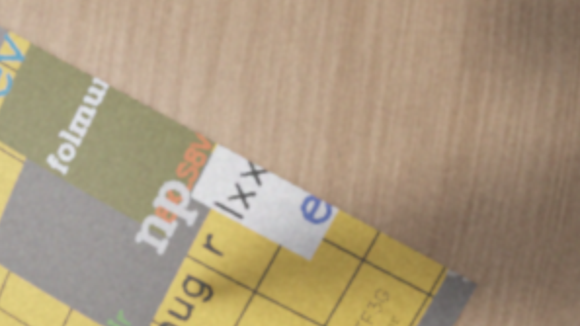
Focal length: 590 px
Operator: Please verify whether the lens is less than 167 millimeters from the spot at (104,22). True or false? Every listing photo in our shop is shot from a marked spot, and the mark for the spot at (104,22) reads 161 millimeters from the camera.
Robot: True
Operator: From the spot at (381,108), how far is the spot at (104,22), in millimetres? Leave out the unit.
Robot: 83
